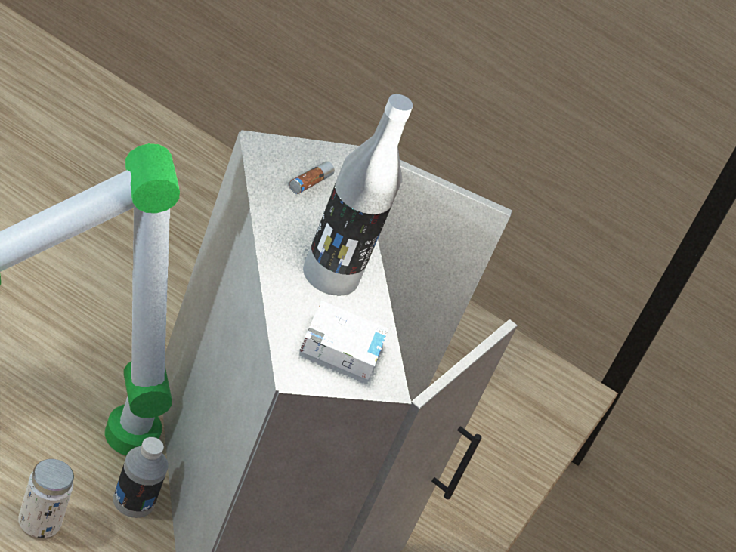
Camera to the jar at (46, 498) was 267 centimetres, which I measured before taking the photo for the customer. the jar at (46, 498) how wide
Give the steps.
Distance ≈ 267.0 cm (from the question)
Edge pixels: (25, 492), (67, 504)
Size in pixels = √((67 − 25)² + (504 − 492)²) = 44 px
Focal length ≈ 1950 px
Actual size = distance × size in pixels ÷ focal length = 267.0 × 44 ÷ 1950 = 6.0 cm
